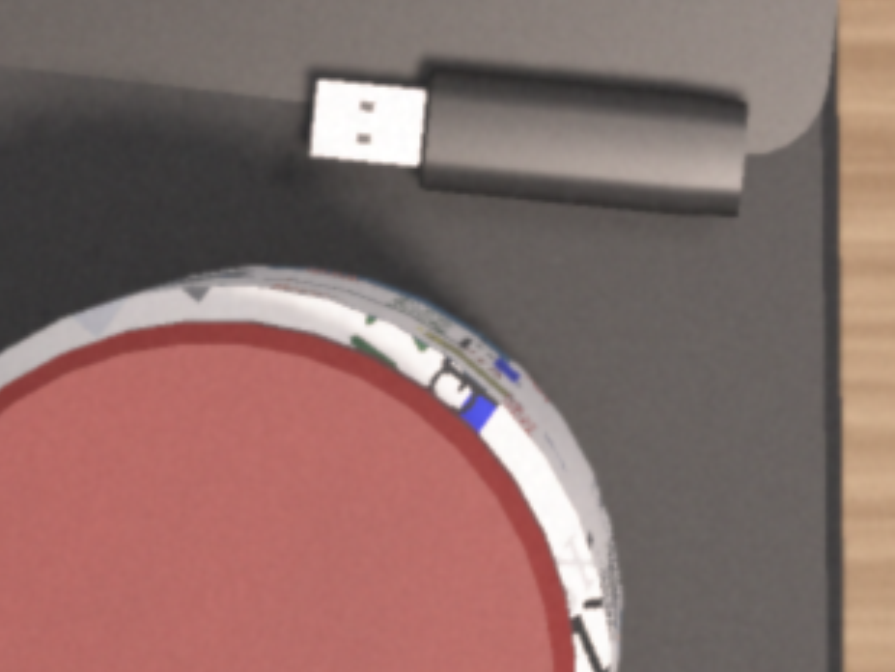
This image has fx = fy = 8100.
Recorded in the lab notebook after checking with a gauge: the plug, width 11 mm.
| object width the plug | 11 mm |
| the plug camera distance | 750 mm |
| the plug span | 40 mm |
